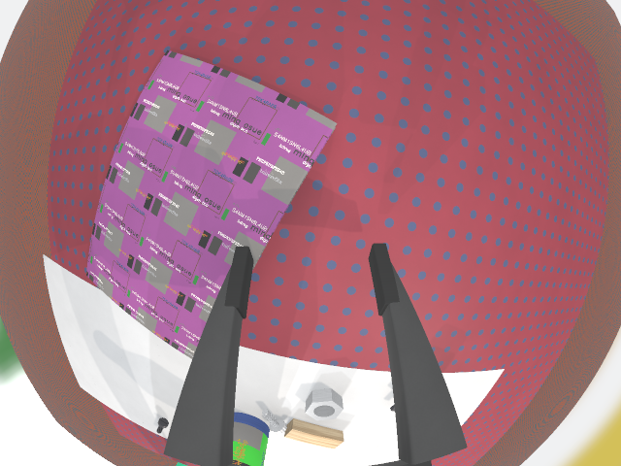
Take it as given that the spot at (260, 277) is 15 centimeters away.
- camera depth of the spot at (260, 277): 15 centimeters.
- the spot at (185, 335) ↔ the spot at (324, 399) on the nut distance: 12 centimeters.
